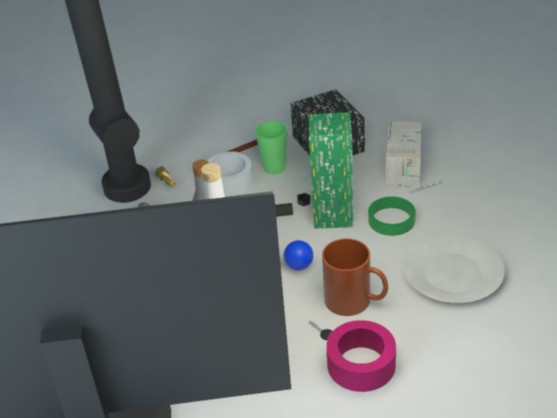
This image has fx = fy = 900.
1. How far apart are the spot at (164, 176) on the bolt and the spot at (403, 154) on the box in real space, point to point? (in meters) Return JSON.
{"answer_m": 0.5}
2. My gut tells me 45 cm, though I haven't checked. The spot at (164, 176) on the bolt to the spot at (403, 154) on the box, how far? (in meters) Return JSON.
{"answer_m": 0.5}
